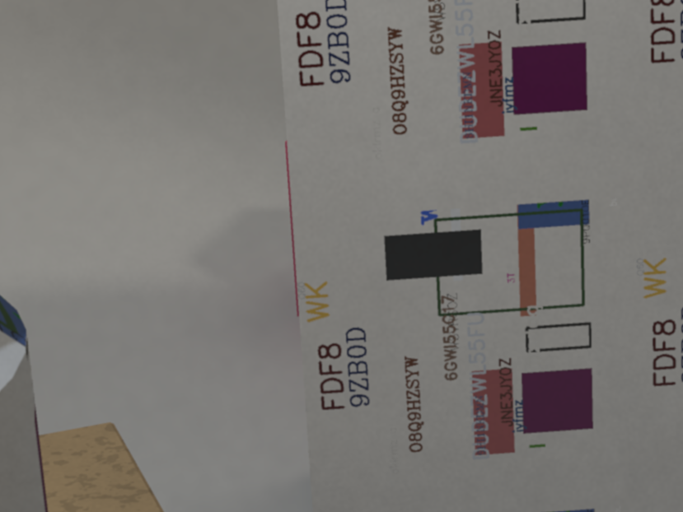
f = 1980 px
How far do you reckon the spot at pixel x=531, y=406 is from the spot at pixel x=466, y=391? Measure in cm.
1.1
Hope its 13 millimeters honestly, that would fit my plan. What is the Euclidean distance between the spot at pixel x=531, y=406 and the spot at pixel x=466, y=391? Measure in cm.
1.1
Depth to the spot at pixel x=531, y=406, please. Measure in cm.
32.8
